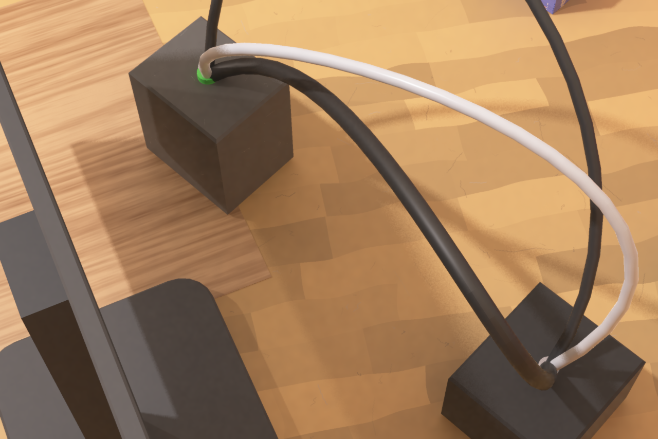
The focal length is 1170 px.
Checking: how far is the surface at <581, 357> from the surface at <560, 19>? around 353 mm
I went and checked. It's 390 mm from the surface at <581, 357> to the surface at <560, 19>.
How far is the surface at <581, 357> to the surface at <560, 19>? 390 mm
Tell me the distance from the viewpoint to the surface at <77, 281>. around 446 mm
